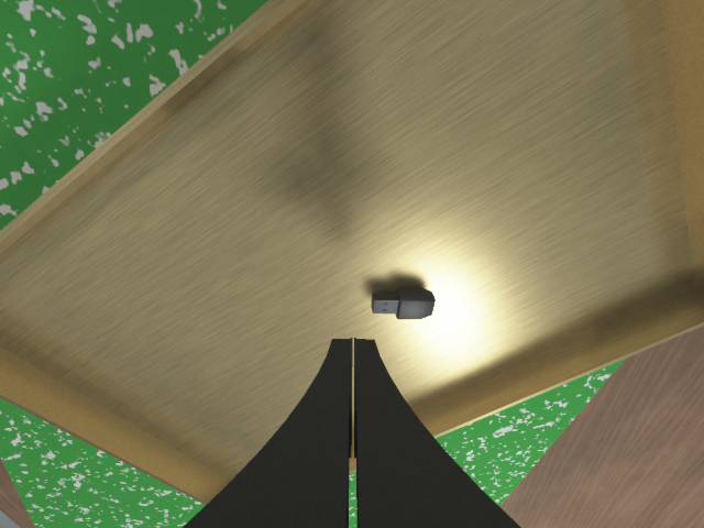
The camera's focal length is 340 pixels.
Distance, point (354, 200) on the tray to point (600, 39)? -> approximately 103 mm
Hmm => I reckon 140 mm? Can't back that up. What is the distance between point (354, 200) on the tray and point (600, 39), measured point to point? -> approximately 103 mm
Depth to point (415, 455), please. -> approximately 67 mm
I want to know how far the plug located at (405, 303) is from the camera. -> approximately 157 mm
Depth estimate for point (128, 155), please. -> approximately 128 mm
